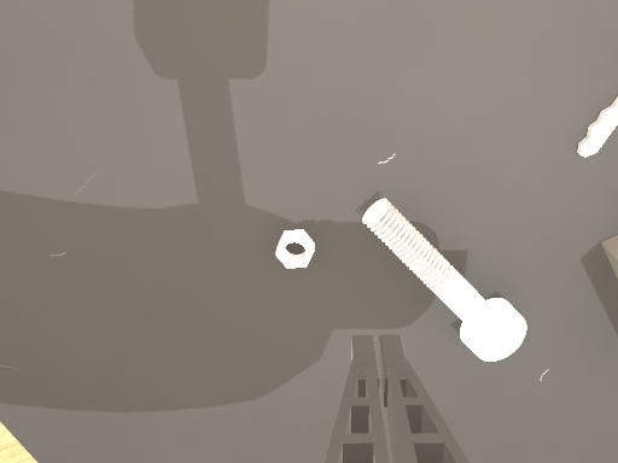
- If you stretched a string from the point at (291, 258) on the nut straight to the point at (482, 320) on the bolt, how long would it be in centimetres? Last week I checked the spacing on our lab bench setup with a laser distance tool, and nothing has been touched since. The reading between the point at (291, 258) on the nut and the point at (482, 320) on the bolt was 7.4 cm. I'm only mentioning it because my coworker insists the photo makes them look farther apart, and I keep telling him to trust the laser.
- 7.4 cm
